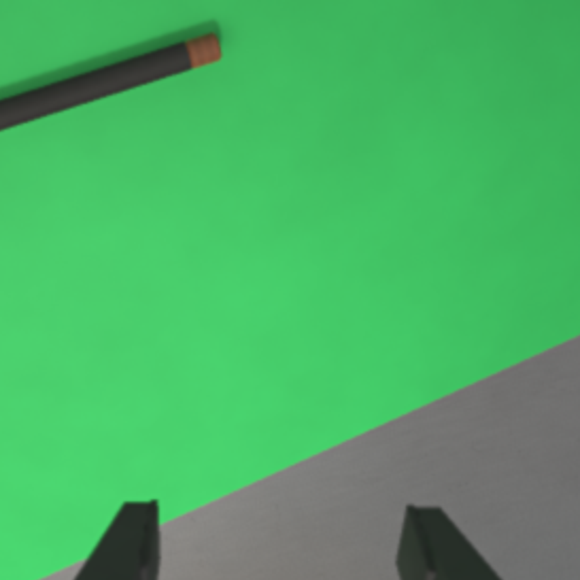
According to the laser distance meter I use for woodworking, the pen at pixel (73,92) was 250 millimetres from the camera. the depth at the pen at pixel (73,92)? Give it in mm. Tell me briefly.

Along the camera's viewing axis, the pen at pixel (73,92) is 250 mm out.

